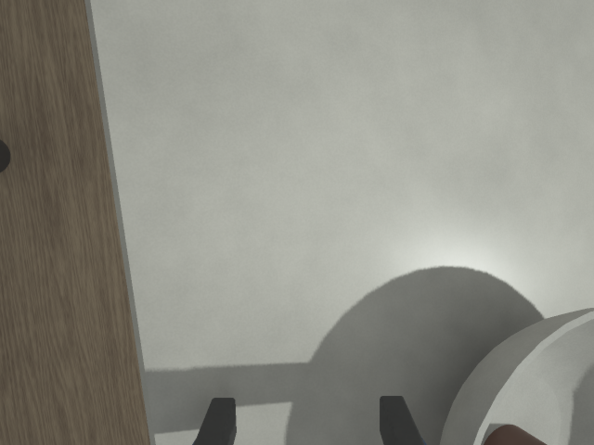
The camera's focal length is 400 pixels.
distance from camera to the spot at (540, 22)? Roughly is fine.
I'd say 20 cm.

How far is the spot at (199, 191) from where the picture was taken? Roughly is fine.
Somewhere near 15 cm.

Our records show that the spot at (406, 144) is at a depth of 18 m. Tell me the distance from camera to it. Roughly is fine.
About 18 cm, going by the photo. Is 18 m a typo?

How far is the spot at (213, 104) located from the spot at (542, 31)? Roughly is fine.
Approximately 17 cm.

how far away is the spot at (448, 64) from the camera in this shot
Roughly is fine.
The camera is 18 cm from the spot at (448, 64).

